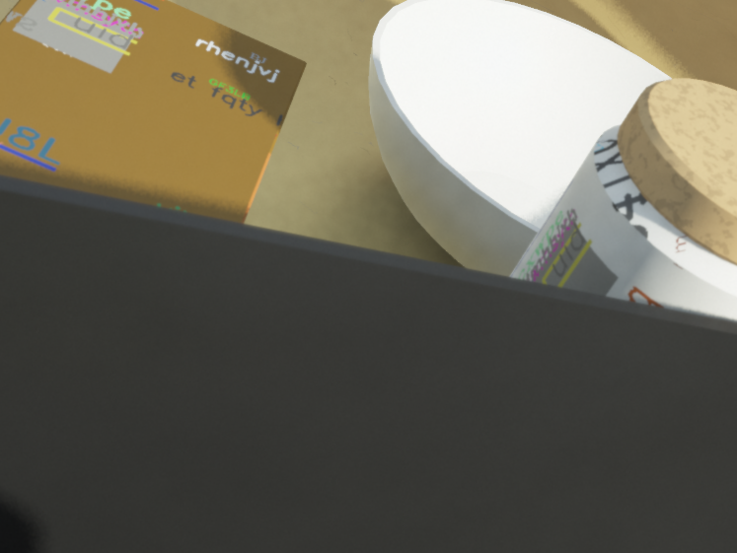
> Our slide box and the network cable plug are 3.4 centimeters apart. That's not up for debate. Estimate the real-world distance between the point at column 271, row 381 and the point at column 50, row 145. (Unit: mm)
About 112 millimeters
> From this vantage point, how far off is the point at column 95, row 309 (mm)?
About 275 millimeters
